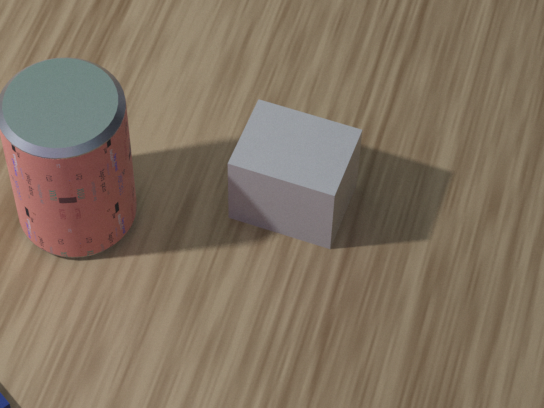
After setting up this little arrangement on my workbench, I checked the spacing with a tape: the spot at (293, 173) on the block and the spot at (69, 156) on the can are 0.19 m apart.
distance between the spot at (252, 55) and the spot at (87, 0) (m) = 0.173
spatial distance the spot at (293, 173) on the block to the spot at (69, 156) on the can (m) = 0.19
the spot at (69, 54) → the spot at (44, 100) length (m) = 0.233
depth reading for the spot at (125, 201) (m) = 1.224
